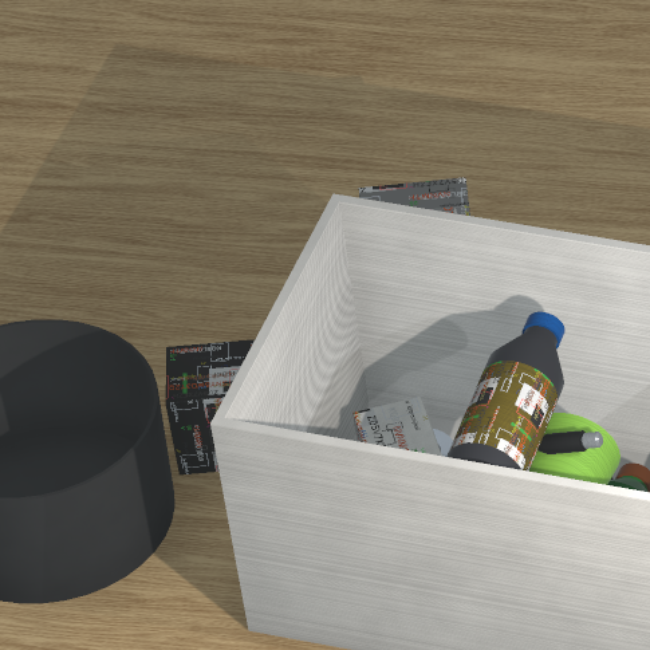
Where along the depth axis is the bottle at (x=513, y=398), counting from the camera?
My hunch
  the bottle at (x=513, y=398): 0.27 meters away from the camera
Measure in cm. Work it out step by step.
True span ≈ 5.7 cm
Endpoints: (481, 378), (553, 407)
Span in pixels = √((553 - 481)² + (407 - 378)²) = 78 px
Focal length ≈ 4290 px
Depth = focal length × true span / span in pixels = 4290 × 5.7 / 78 = 313.5 cm
